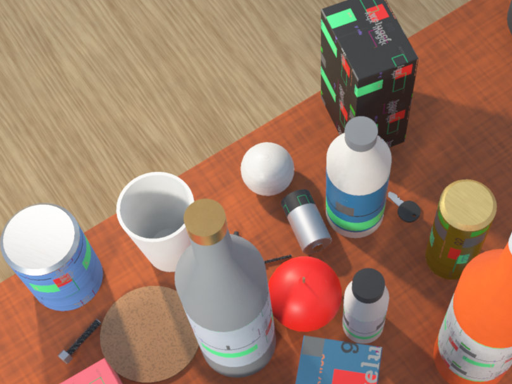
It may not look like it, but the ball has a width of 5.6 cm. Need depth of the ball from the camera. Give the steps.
Actual span ≈ 5.6 cm (from the question)
Edge pixels: (240, 168), (293, 168)
Span in pixels = 293 - 240 = 53 px
Focal length ≈ 930 px
Distance from the camera = focal length × actual span / span in pixels = 930 × 5.6 / 53 = 98.3 cm
